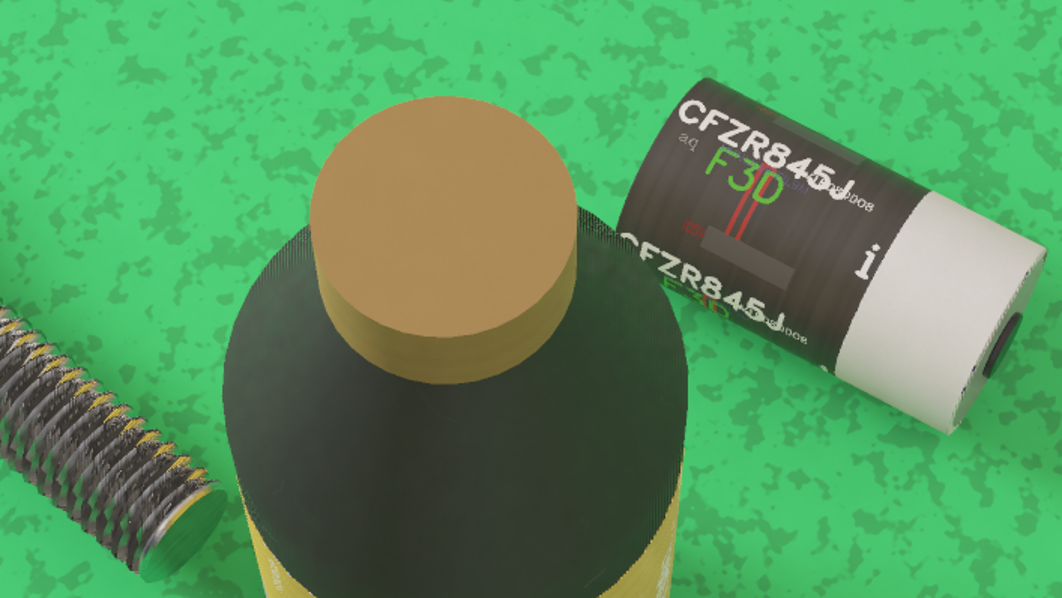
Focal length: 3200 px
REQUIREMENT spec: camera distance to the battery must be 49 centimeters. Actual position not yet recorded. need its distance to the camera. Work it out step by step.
True size ≈ 3.2 cm
Opposite edges: (778, 346), (873, 162)
Apparent size = sqrt((873 - 778)^2 + (346 - 162)^2) = 207 px
Distance = focal length * true size / apparent size = 3200 * 3.2 / 207 = 49.5 cm
